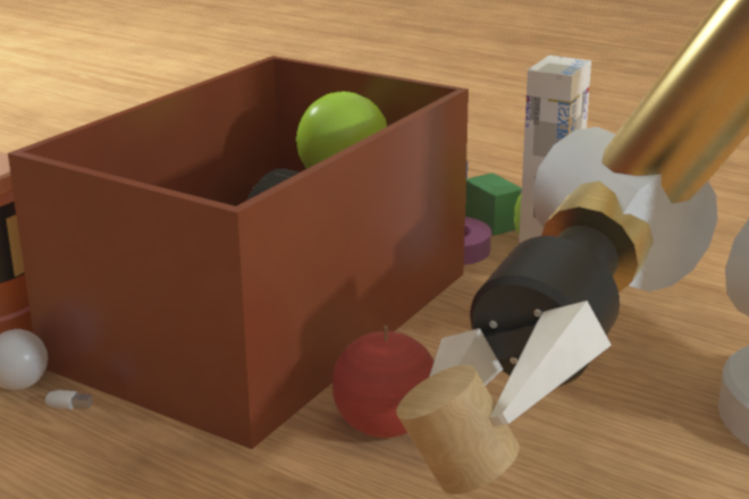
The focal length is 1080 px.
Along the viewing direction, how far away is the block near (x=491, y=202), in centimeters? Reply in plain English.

The depth is 101.7 cm.

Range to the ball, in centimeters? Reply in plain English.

Around 75.4 cm.

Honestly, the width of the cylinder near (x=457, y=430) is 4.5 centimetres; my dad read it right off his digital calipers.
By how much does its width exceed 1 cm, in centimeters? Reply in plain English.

Going by the figure you gave, it's 3.5 cm.

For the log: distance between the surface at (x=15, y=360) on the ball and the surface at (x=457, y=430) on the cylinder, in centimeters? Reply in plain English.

35.4 cm

